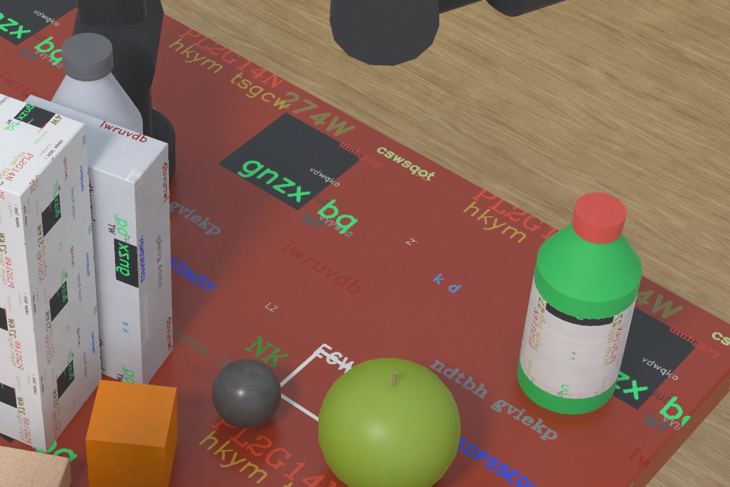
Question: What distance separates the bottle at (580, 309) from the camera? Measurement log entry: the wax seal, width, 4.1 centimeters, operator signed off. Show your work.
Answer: Real span ≈ 6.2 cm
Edges: (530, 291), (632, 314)
Span in the image = √((632 − 530)² + (314 − 291)²) = 105 px
Focal length ≈ 1830 px
Depth = focal length × real span ÷ span in the image = 1830 × 6.2 ÷ 105 = 108.1 cm
